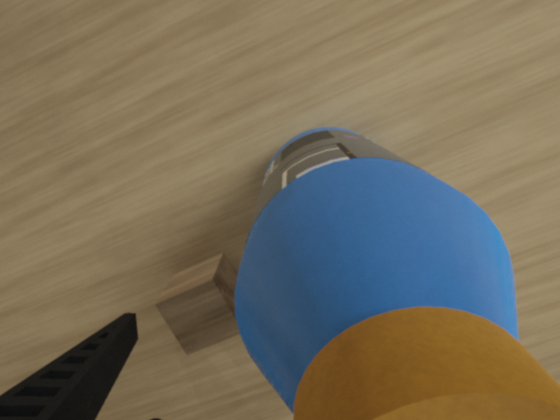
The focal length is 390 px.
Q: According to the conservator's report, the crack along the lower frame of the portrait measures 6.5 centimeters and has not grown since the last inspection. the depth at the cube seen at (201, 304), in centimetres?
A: ~14.4 centimeters.
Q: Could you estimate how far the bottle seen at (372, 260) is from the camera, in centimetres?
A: ~5.1 centimeters.
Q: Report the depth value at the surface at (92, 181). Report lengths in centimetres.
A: ~15.6 centimeters.
